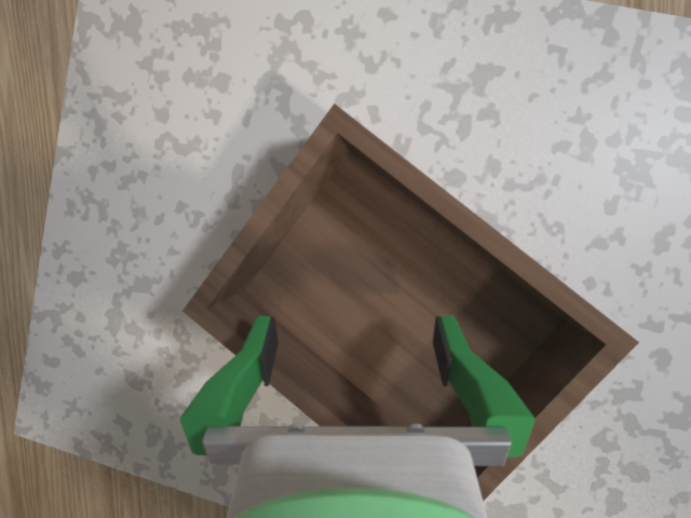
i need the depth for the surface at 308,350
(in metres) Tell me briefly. Its depth is about 0.201 m.
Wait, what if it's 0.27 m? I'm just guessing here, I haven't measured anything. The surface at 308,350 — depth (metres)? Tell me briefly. I'd estimate 0.201 m.
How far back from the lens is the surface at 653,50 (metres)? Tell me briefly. 0.175 m.
